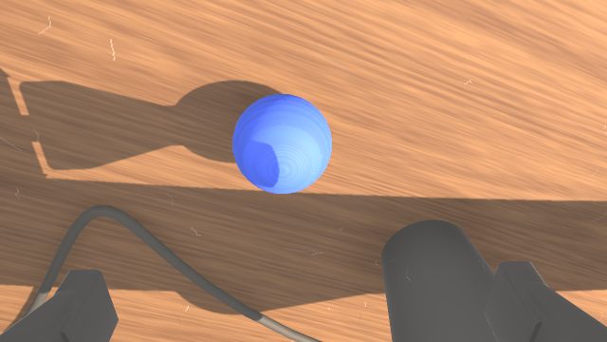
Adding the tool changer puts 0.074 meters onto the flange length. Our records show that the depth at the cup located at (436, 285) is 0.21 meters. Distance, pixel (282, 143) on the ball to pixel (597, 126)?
It comes to 0.179 meters.

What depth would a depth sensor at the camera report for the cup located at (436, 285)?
That's given as 0.21 meters.

